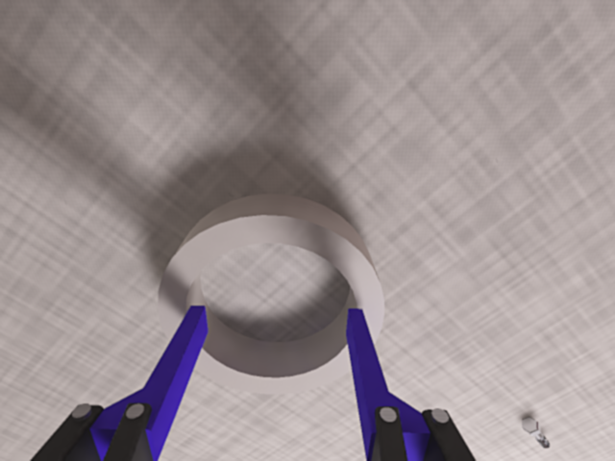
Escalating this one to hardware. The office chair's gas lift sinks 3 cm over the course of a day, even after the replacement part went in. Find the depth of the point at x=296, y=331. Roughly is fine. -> The scene depth at the point at x=296, y=331 is 19 cm.
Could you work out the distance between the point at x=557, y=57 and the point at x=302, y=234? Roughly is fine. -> Between the point at x=557, y=57 and the point at x=302, y=234, the distance is 12 cm.
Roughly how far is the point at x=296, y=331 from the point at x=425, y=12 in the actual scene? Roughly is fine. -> Taking depth into account, the point at x=296, y=331 and the point at x=425, y=12 are 16 cm apart.
